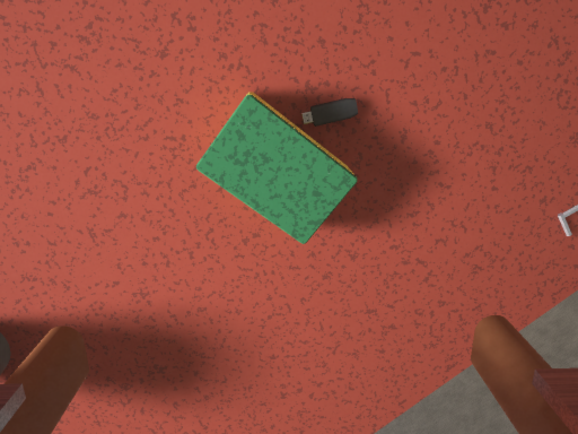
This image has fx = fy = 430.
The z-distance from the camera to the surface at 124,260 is 13.5 inches.
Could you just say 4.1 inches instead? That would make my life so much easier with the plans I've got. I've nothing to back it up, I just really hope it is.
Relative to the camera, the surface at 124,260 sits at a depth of 13.5 inches.
